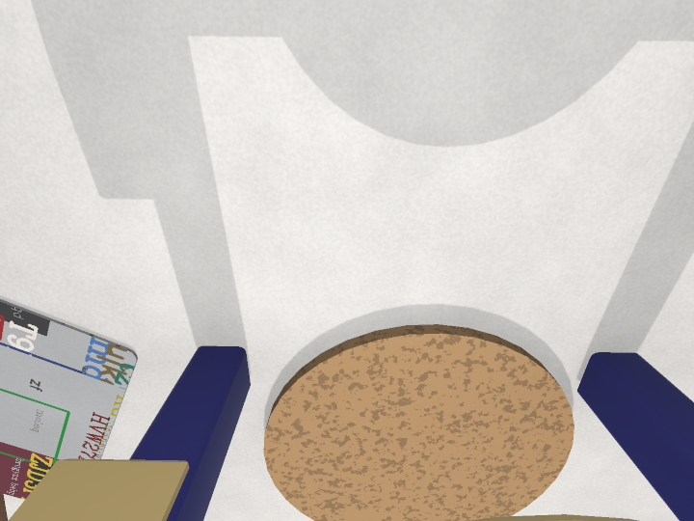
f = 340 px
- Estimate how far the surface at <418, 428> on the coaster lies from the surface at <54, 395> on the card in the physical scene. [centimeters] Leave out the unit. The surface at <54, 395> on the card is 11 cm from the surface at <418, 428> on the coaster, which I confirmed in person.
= 11
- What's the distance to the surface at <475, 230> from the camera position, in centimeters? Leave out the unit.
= 8.1
